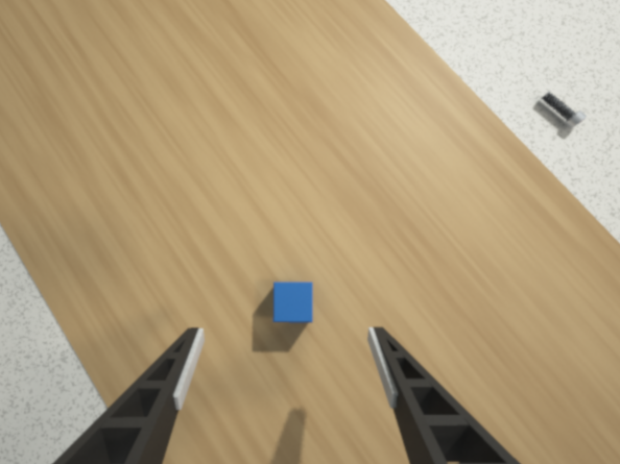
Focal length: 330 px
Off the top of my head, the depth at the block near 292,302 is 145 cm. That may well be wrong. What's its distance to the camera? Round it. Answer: 16 cm
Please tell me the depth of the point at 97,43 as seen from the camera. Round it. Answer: 20 cm
